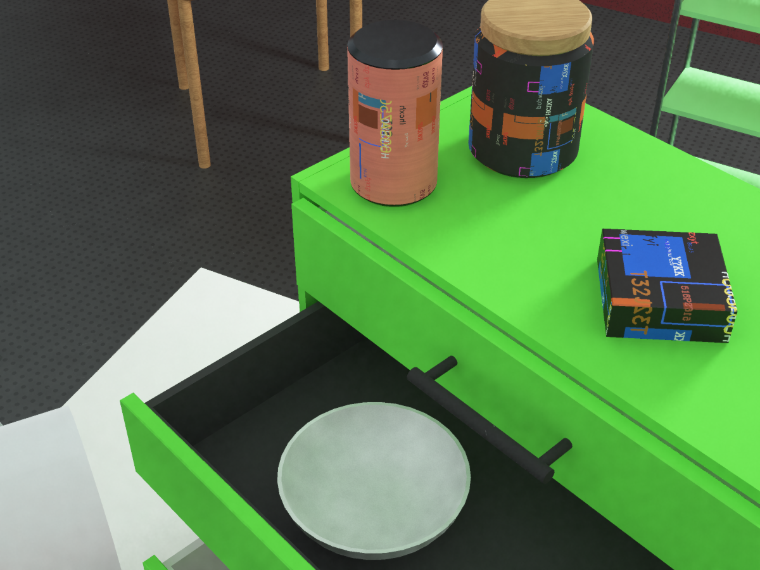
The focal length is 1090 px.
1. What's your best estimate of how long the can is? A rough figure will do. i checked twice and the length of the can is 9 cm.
9 cm.
